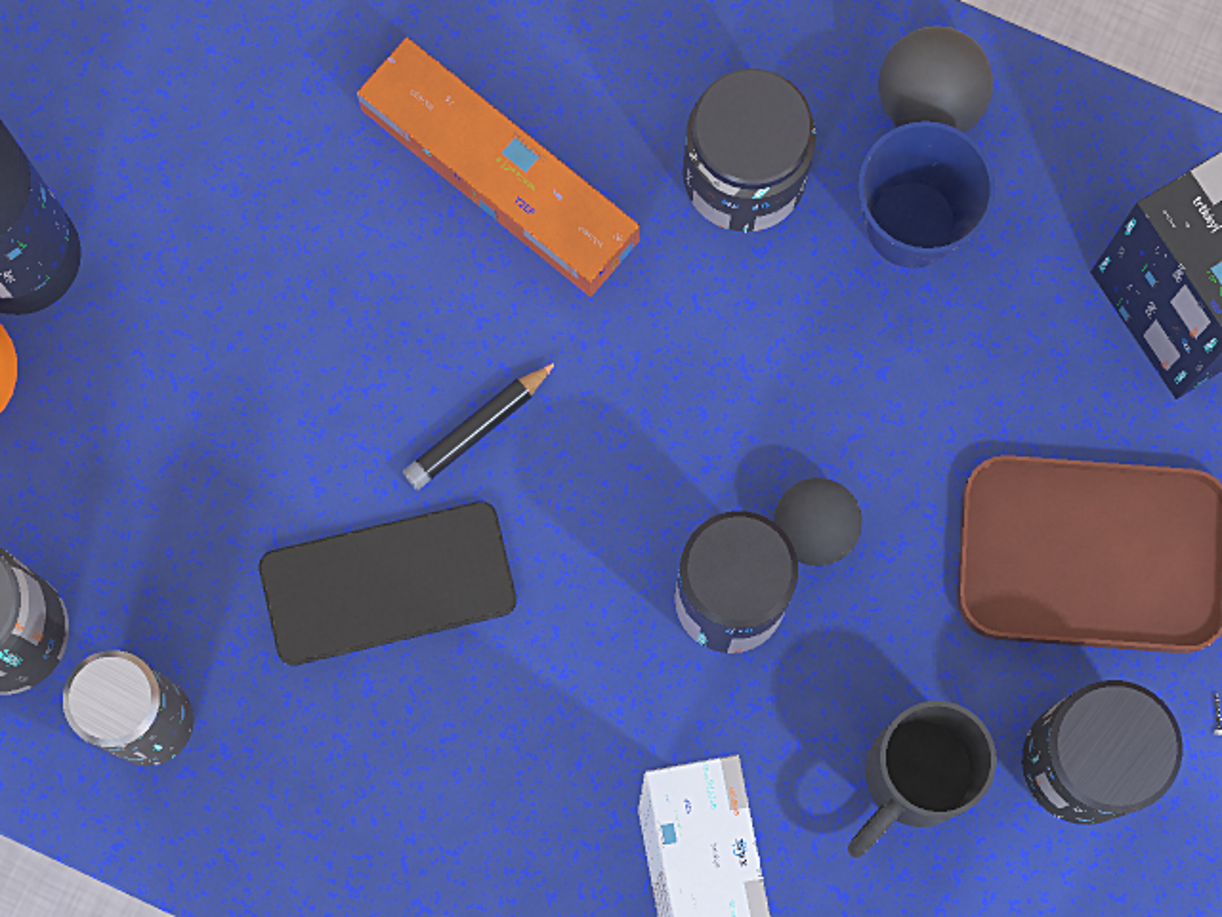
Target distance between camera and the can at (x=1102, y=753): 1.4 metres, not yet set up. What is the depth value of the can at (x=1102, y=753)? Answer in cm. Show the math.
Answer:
Real size ≈ 7.3 cm
Opposite edges: (1072, 693), (1131, 813)
Size in pixels = sqrt((1131 - 1072)^2 + (813 - 693)^2) = 134 px
Focal length ≈ 2720 px
Depth = focal length * real size / size in pixels = 2720 * 7.3 / 134 = 148.2 cm
